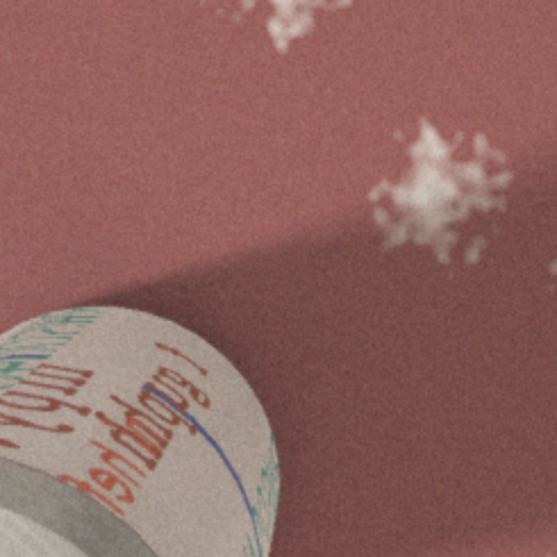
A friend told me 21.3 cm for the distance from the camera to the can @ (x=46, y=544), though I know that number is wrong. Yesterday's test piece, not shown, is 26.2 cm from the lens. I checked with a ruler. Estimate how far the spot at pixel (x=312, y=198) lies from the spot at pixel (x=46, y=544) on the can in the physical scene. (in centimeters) It's about 11.8 centimeters.
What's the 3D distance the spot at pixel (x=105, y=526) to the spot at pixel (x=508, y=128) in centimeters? It comes to 13.1 centimeters.
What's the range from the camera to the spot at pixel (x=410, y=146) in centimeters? The depth is 23.6 centimeters.
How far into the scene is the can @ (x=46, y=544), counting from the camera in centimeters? Looks like 13.6 centimeters.
